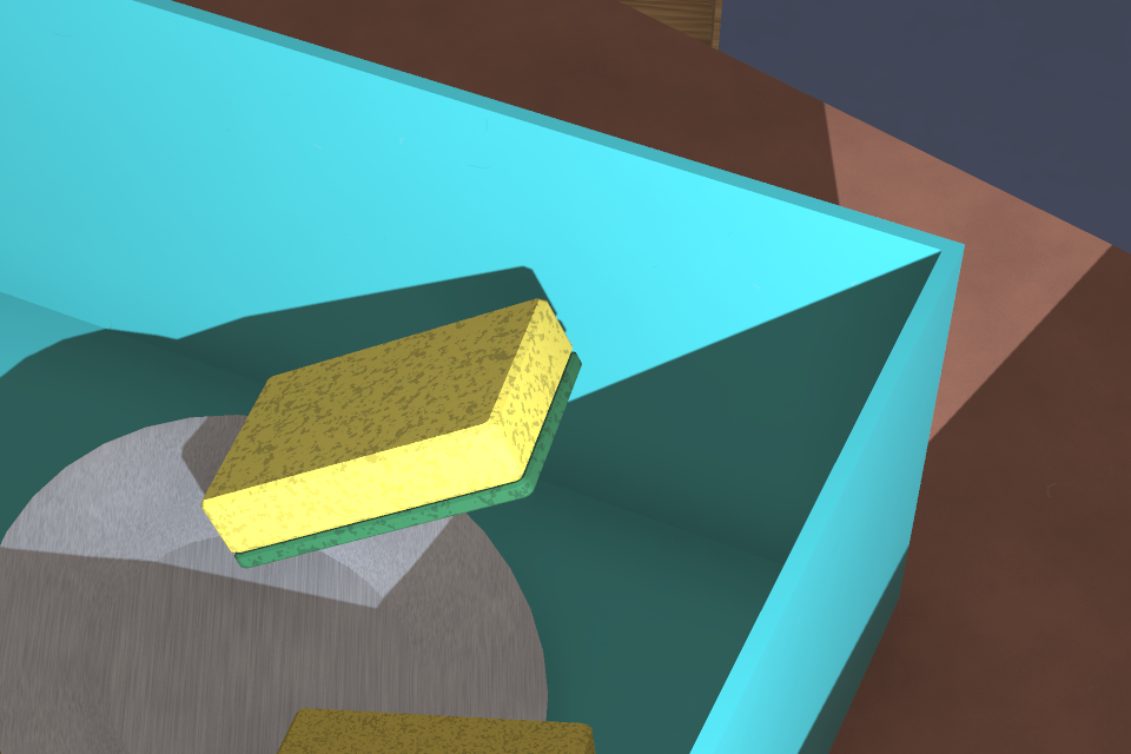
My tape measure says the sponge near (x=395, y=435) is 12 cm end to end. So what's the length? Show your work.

Real size = 12.0 cm, as given
So the length is 12.0 cm.
